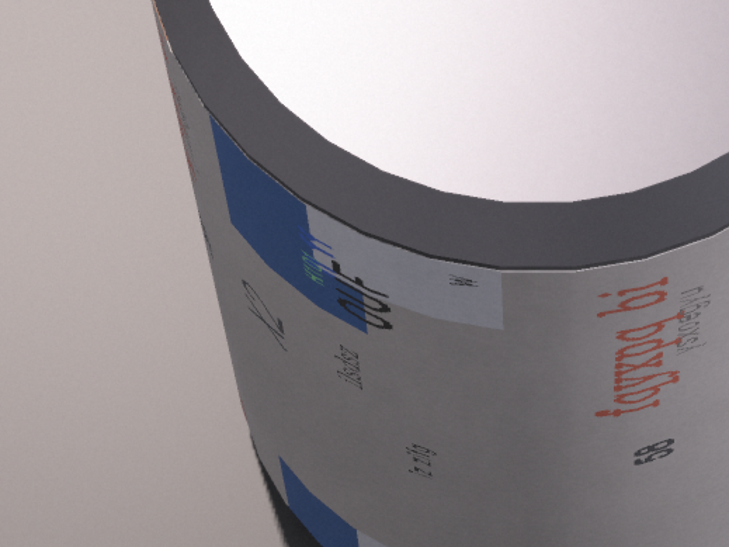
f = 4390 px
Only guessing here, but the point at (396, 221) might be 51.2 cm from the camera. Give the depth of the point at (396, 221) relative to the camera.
Roughly 35 cm
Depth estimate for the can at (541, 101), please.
Roughly 35 cm
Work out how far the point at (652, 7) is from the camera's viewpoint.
Roughly 35.2 cm
